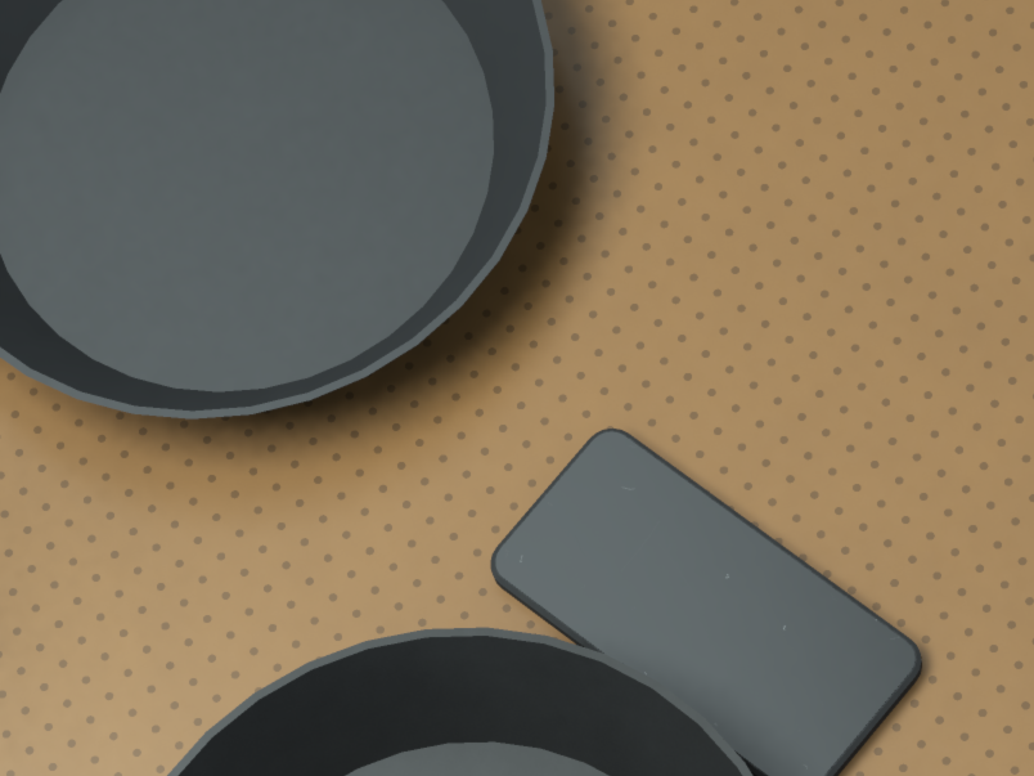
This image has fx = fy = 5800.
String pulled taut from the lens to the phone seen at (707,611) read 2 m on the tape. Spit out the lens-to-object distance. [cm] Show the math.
Depth = 200.0 cm (your figure)
There's nothing to calculate: the depth is 200.0 cm.
